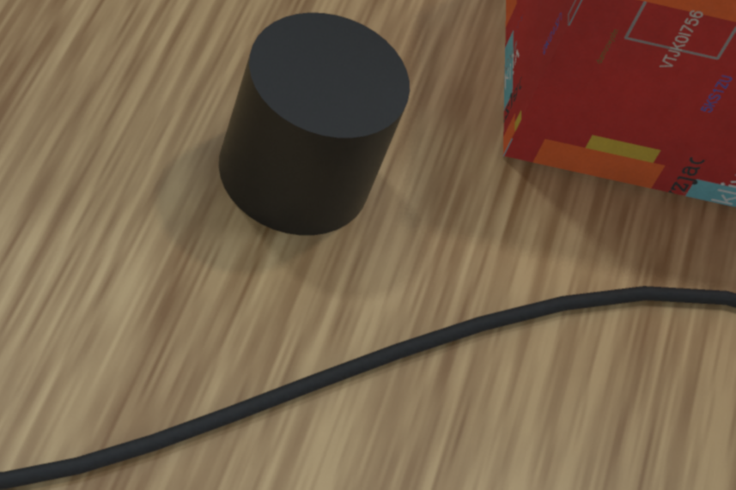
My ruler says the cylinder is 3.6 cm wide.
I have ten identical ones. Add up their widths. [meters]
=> 0.36
